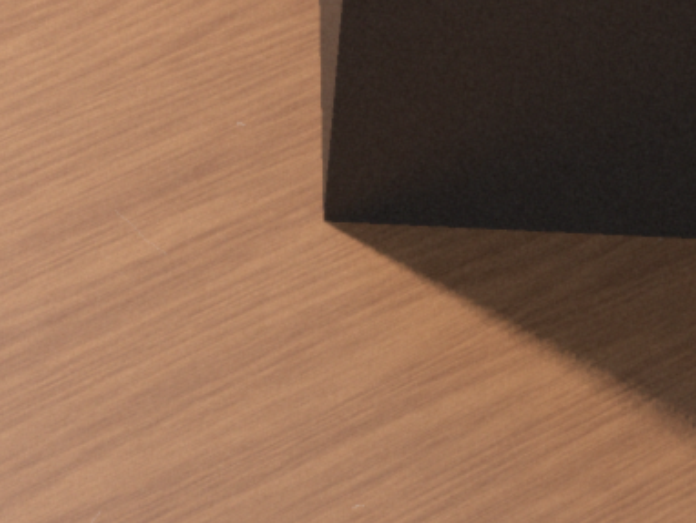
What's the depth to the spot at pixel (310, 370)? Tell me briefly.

Looks like 107.6 centimetres.

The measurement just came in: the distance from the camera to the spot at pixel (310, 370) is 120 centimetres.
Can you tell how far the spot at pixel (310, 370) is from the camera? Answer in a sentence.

The camera is 120 centimetres from the spot at pixel (310, 370).

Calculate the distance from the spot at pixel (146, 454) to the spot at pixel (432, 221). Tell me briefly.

Straight line: 13.2 centimetres.

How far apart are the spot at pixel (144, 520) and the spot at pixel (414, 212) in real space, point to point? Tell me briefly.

Straight line: 15.1 centimetres.

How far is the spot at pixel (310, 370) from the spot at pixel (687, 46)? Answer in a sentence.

It comes to 14 centimetres.

